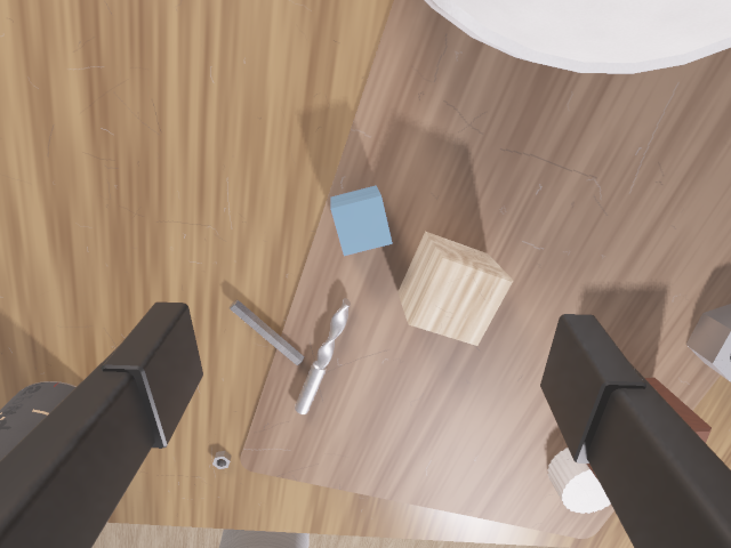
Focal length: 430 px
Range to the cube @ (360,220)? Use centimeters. The cube @ (360,220) is at a depth of 19.6 centimeters.
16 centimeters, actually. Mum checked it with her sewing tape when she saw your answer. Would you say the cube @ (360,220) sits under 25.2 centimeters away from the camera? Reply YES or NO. YES
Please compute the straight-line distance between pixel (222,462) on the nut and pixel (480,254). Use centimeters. Measured in 3D, the distance from pixel (222,462) on the nut to pixel (480,254) is 16.7 centimeters.
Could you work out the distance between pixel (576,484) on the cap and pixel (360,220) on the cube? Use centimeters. The Euclidean distance from pixel (576,484) on the cap to pixel (360,220) on the cube measures 18.3 centimeters.
